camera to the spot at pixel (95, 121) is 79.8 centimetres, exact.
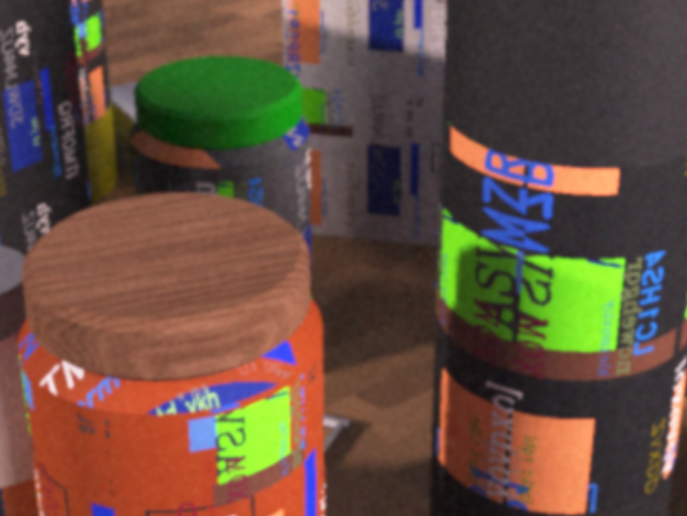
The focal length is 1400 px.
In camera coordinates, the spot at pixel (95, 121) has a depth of 79.8 centimetres.
